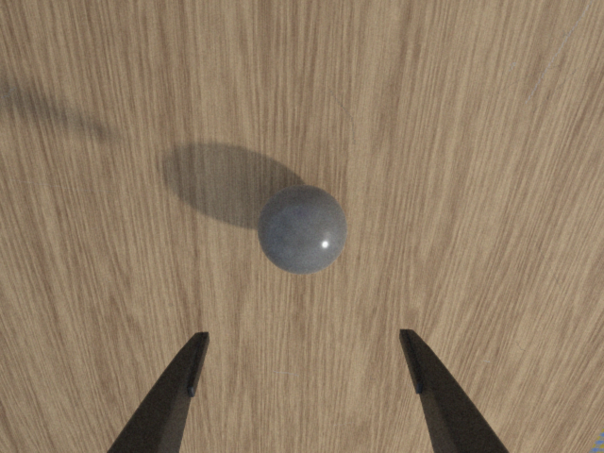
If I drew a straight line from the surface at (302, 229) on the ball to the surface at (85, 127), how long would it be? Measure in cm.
11.5 centimeters.

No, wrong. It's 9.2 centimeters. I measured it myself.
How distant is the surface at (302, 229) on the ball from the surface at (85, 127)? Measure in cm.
9.2 centimeters.

